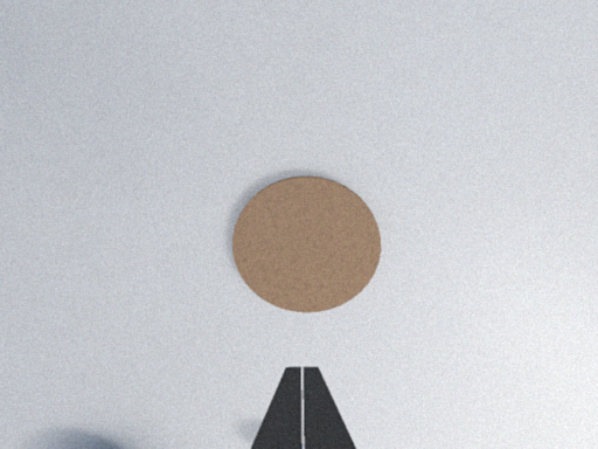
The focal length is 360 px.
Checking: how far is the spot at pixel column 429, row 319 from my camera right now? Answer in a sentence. The range from the camera to the spot at pixel column 429, row 319 is 0.25 meters.
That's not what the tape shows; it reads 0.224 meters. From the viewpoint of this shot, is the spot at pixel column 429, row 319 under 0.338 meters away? Yes.
